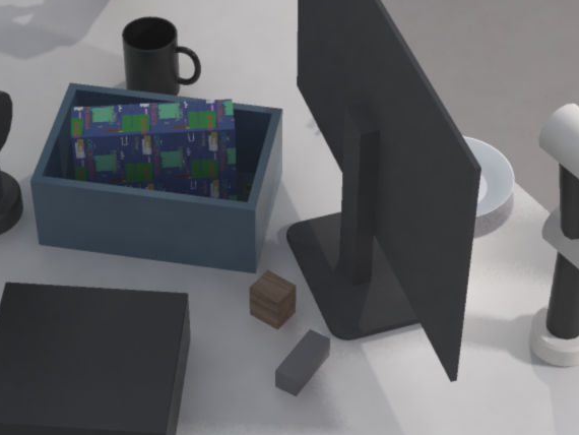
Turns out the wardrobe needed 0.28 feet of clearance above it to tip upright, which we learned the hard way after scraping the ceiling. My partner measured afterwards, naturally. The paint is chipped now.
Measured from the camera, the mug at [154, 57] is 8 feet away.
